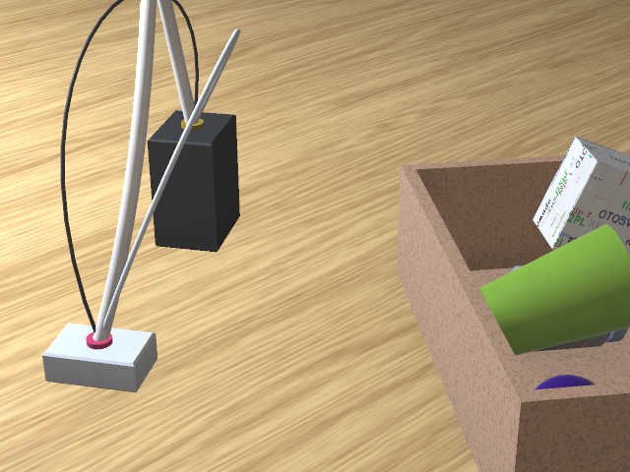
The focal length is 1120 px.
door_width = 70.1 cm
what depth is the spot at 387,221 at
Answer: Approx. 125.6 cm.
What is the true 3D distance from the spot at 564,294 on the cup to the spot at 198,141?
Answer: Approx. 45.4 cm.
